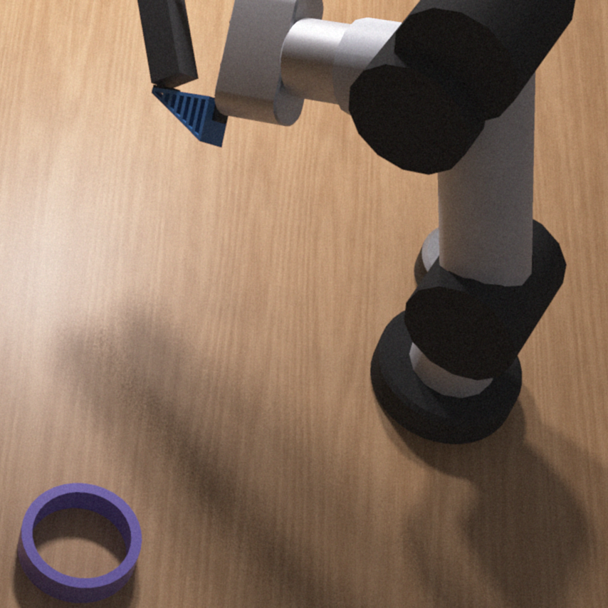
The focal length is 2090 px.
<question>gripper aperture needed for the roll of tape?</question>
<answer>0.3 ft</answer>
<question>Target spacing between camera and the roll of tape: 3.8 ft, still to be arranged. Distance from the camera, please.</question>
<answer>5.3 ft</answer>
